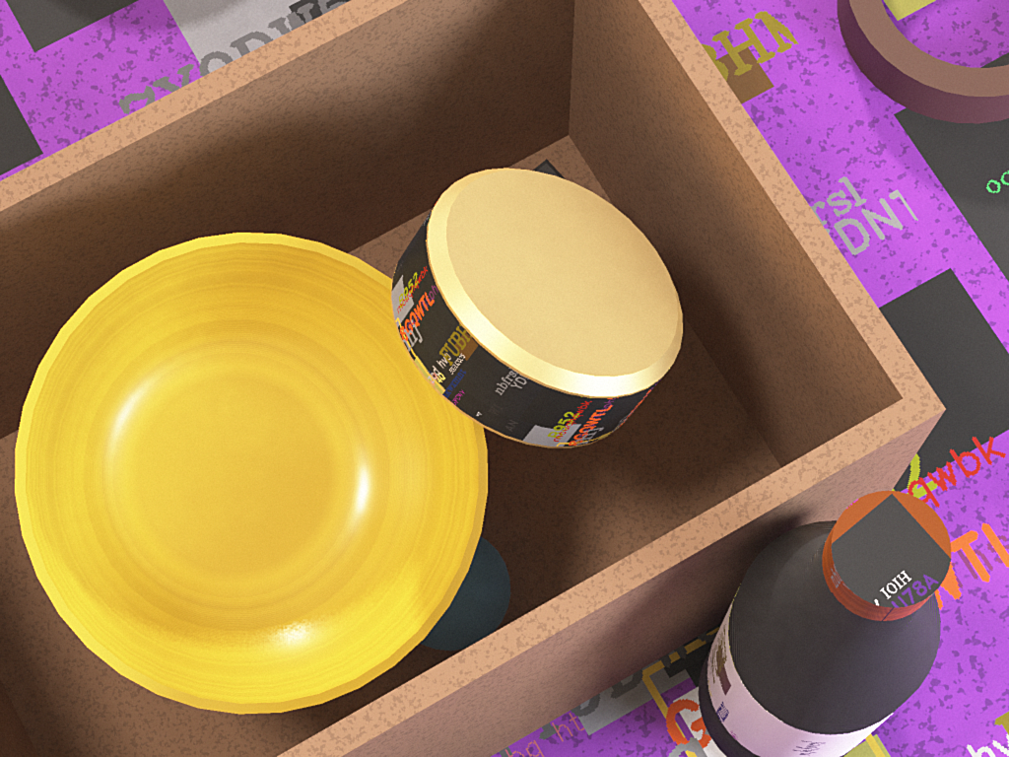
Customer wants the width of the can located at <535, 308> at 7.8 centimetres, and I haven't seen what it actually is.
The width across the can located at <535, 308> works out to 8.3 centimetres.
